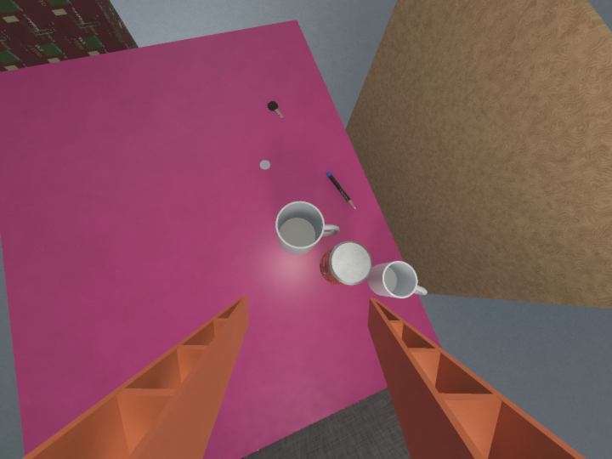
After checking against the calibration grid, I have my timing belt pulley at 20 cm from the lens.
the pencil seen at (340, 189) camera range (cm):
51.6
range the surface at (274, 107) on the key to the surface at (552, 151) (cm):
59.5
